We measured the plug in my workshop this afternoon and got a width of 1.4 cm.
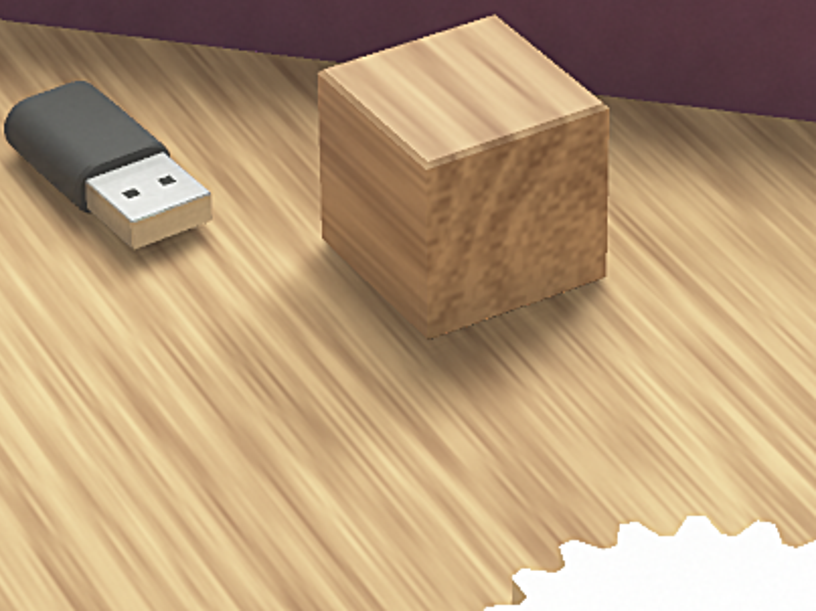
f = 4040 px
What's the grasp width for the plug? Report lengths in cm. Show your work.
Physical span = 1.4 cm (your figure)
There's nothing to calculate: the width is 1.4 cm.
